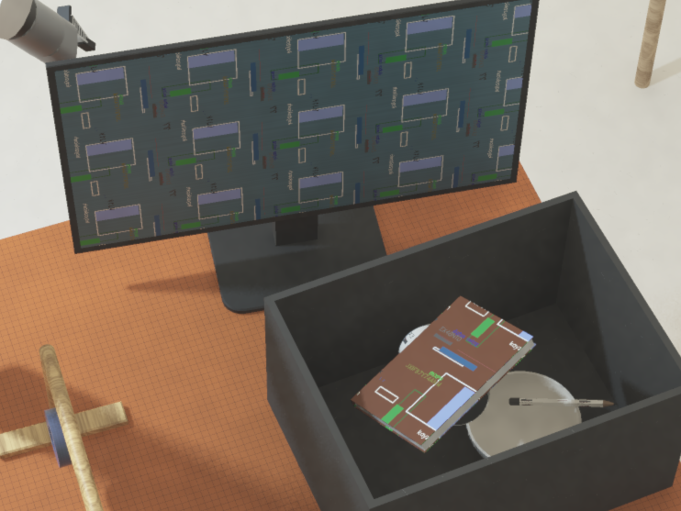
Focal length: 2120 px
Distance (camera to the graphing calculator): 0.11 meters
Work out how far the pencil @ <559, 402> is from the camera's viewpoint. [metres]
The distance from the camera to the pencil @ <559, 402> is 2.54 meters.

